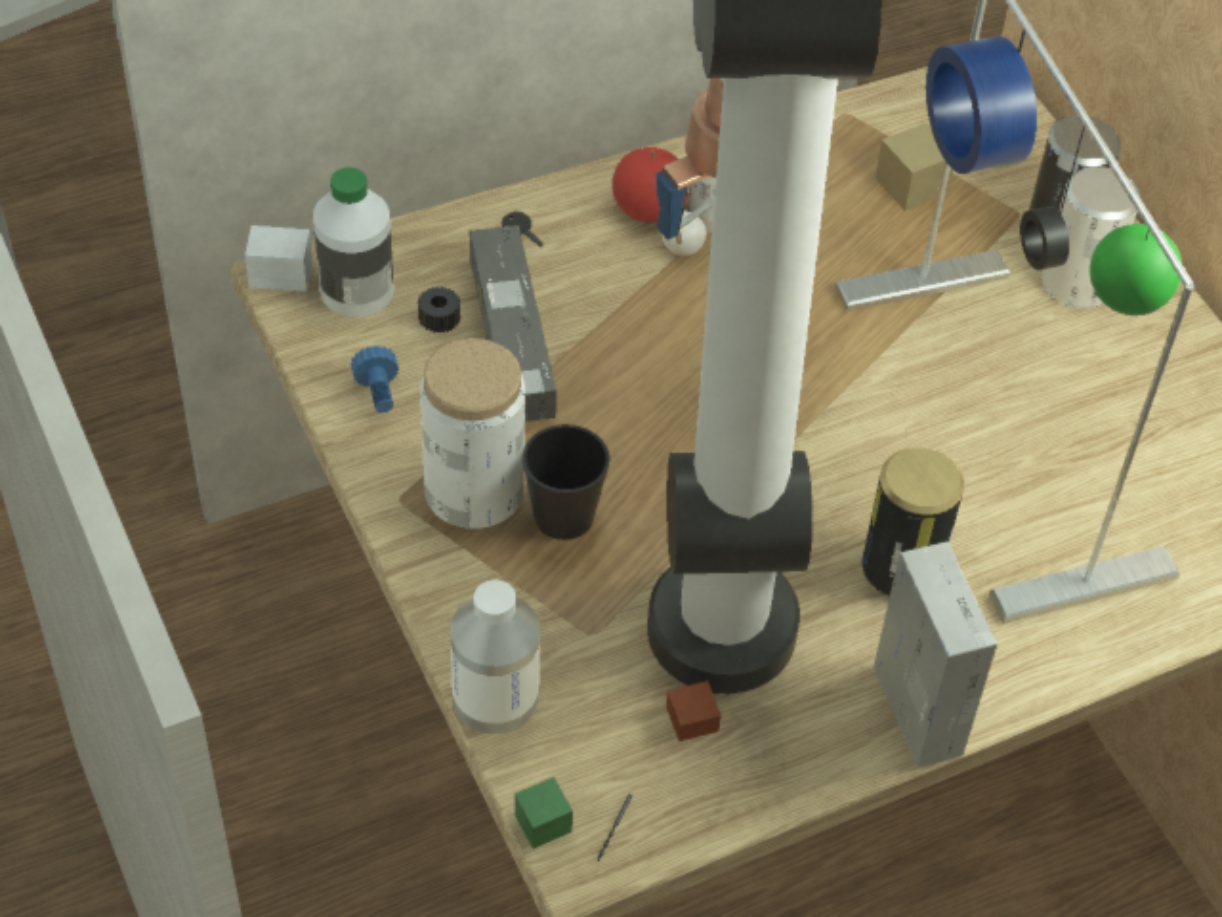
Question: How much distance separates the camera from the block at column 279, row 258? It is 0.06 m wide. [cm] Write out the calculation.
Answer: Actual size = 6.0 cm (given)
Edge pixels: (245, 255), (311, 261)
Size in the image = √((311 − 245)² + (261 − 255)²) = 66 px
Focal length ≈ 2200 px
Depth = focal length × actual size ÷ size in the image = 2200 × 6.0 ÷ 66 = 200.0 cm
